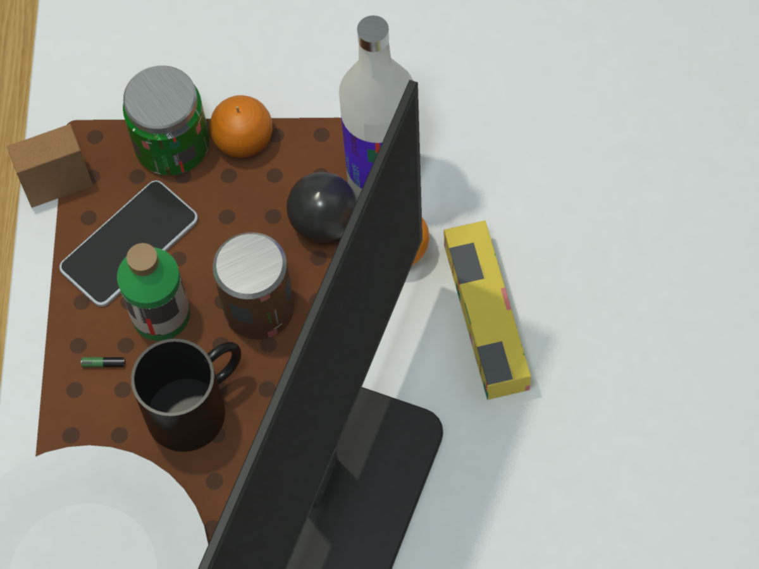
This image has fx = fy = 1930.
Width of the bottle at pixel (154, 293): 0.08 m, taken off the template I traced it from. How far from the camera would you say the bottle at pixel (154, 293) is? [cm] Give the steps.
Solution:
True span = 8.0 cm, as given
Edges: (124, 301), (182, 281)
Span in the image = √((182 - 124)² + (301 - 281)²) = 61 px
Distance from the camera = focal length · true span / span in the image = 1930 · 8.0 / 61 = 253.1 cm
